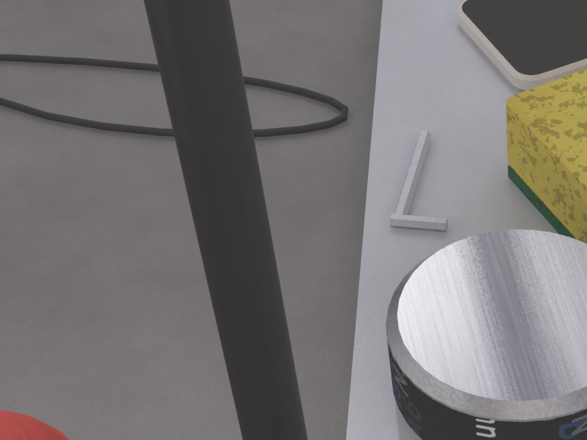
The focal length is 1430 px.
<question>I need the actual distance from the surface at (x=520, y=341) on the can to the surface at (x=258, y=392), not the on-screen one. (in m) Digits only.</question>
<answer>0.158</answer>
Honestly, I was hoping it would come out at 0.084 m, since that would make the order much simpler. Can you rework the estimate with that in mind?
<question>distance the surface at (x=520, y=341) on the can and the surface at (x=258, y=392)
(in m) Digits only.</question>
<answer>0.158</answer>
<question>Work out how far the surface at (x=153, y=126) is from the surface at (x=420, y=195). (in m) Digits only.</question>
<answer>0.139</answer>
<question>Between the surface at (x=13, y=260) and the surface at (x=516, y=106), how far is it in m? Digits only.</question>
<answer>0.211</answer>
